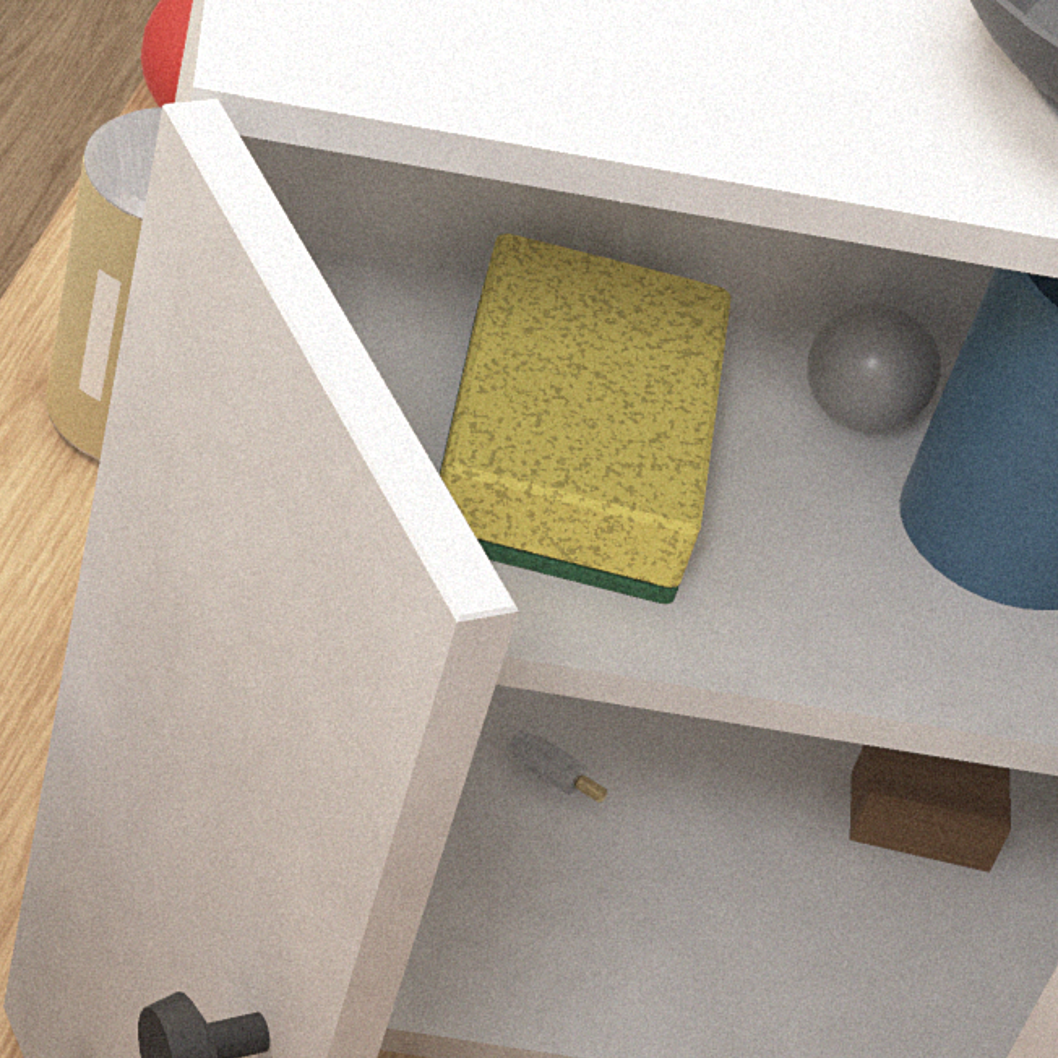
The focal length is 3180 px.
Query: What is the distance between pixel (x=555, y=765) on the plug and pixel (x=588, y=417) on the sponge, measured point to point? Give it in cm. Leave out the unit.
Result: 19.9
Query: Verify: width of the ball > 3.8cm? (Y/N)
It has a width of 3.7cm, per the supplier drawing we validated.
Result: N
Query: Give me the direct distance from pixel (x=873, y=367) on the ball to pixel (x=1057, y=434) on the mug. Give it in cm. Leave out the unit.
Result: 7.2
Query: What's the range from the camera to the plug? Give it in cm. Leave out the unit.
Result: 101.6
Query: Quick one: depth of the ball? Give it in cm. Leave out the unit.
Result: 89.3
